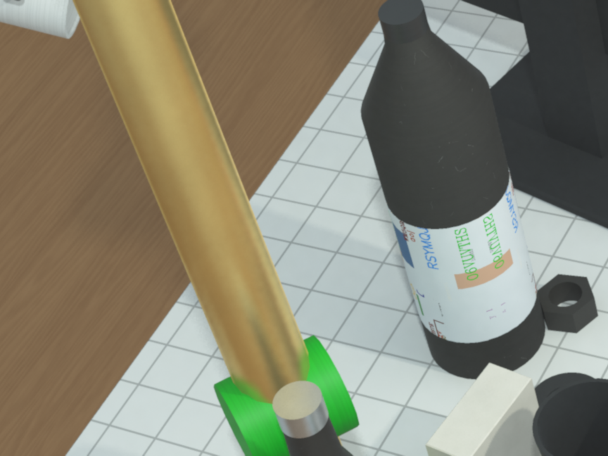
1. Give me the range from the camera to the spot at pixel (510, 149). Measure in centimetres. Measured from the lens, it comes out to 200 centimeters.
200 centimeters
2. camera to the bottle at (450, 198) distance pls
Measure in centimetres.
around 166.8 centimeters
